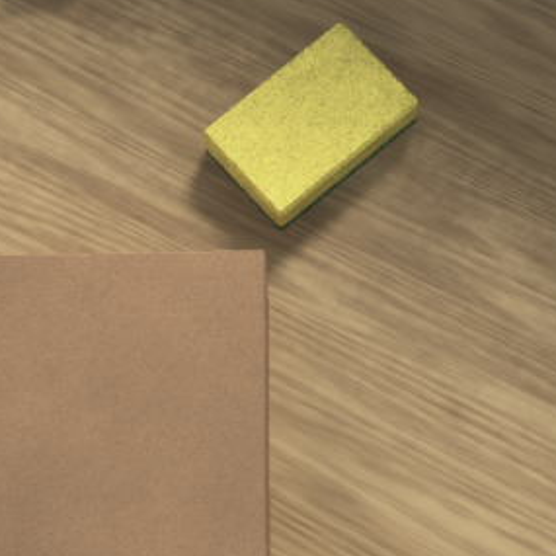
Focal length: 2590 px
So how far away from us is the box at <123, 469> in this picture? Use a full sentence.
The range from the camera to the box at <123, 469> is 1.26 meters.
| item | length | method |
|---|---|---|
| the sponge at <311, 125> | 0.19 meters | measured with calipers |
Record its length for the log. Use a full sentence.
The longest visible dimension of the sponge at <311, 125> is 0.19 meters.
